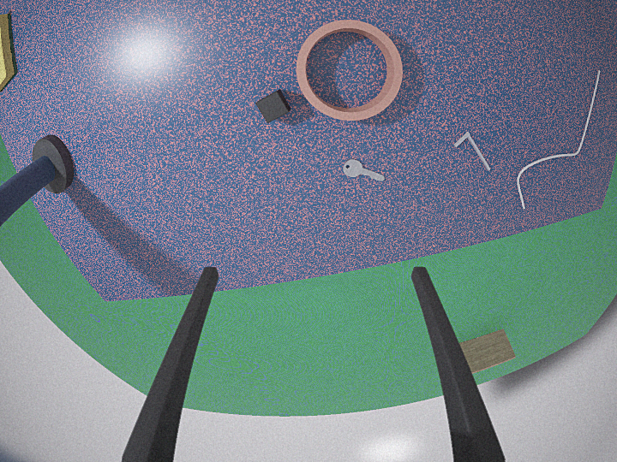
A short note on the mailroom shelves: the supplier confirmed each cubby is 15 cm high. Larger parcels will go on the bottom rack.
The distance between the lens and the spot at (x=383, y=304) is 175 cm.
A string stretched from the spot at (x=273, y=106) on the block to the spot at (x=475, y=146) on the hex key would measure 22 cm.
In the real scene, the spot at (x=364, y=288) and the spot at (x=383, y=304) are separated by 24 cm, point to point.
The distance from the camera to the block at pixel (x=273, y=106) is 21 cm.
